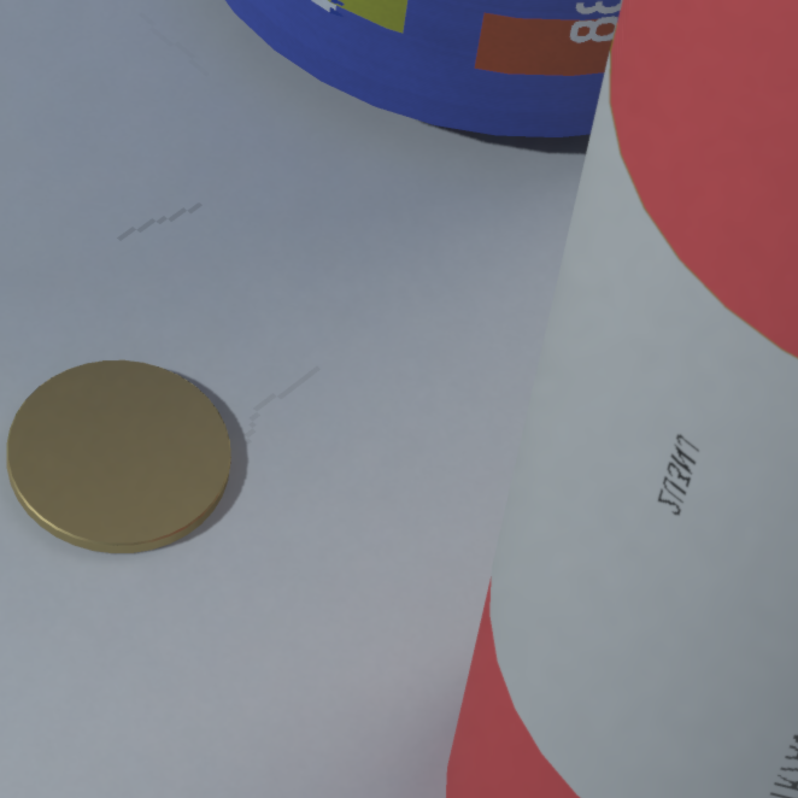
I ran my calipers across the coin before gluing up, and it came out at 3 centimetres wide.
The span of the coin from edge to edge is 3 centimetres.
